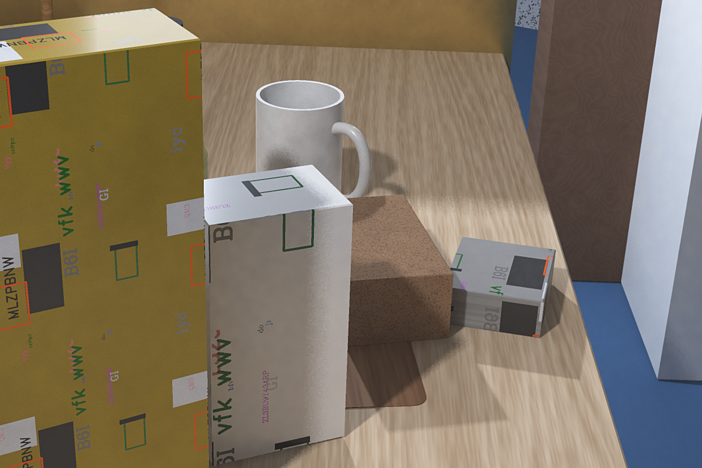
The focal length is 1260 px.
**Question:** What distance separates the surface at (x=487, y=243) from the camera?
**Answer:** 1.006 m

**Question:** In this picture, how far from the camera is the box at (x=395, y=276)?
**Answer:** 0.9 m

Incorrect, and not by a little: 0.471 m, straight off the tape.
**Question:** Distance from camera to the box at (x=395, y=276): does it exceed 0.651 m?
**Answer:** No

